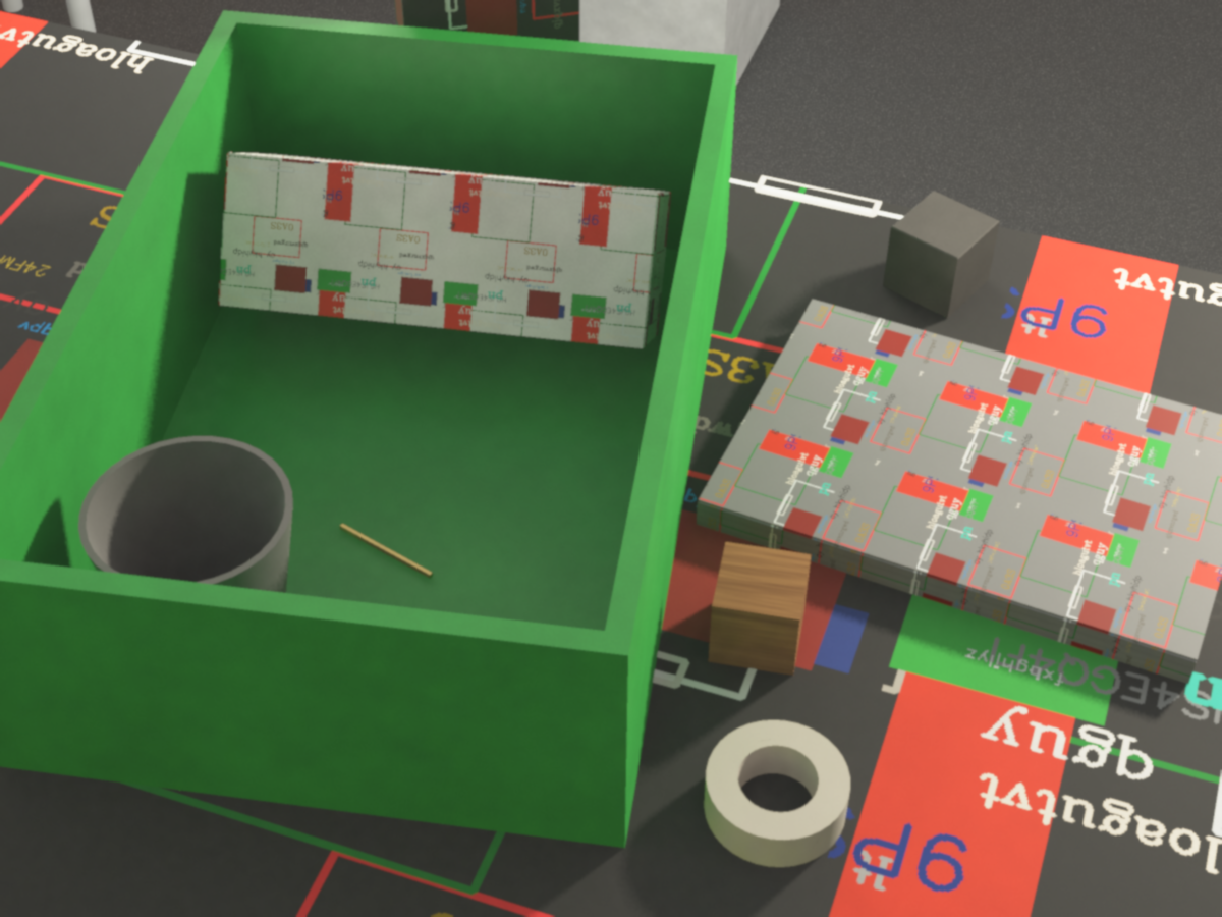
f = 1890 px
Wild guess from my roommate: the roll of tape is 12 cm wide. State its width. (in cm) About 5.6 cm
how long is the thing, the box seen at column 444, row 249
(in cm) About 21.1 cm
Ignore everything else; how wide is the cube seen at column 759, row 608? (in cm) About 3.8 cm
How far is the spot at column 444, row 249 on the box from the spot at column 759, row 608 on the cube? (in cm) About 23.8 cm
